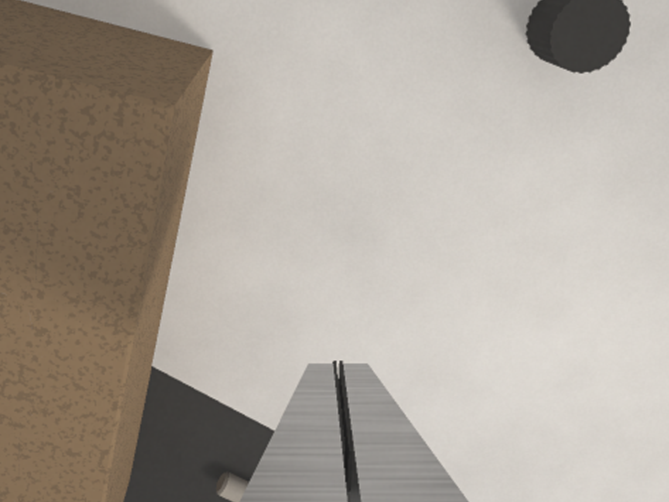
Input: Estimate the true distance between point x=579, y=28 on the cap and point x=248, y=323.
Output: Approx. 0.134 meters.
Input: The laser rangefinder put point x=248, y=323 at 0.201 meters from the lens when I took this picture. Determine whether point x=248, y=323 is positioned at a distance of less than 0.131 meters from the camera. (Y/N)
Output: N.
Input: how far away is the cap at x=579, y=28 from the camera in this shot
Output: Approx. 0.148 meters.
